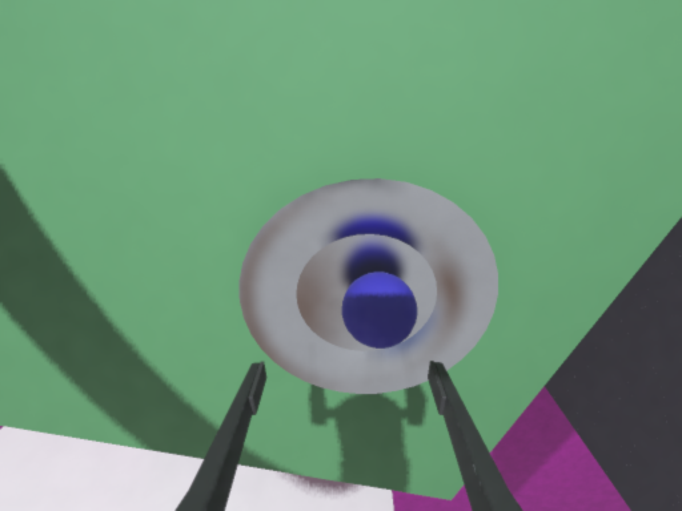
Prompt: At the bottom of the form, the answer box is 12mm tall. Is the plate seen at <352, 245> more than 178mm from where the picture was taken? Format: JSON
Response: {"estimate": true}

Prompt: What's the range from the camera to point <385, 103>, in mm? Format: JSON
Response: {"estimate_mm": 189}

